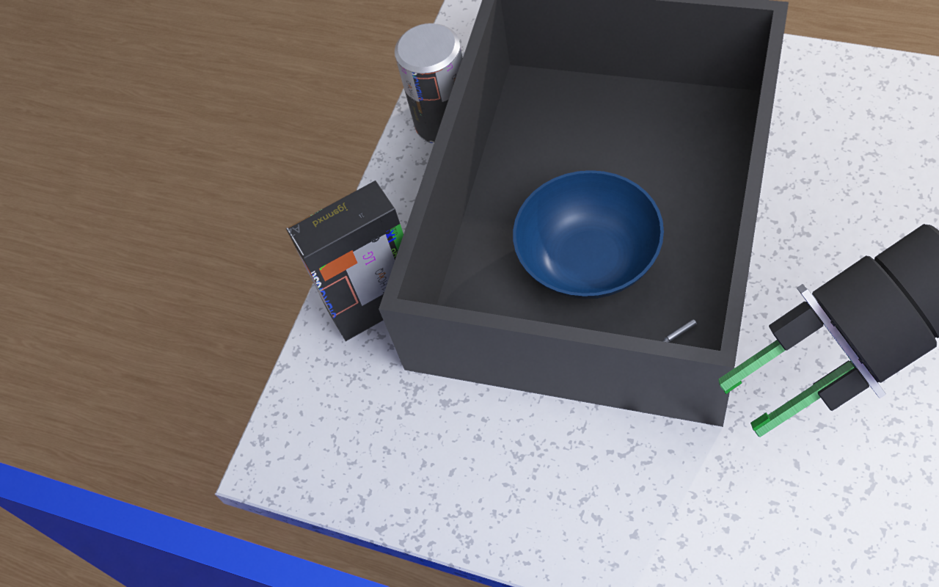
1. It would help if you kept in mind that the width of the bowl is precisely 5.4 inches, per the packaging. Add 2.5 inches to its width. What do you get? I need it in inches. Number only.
7.9
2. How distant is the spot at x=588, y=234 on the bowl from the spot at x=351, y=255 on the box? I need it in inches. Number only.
10
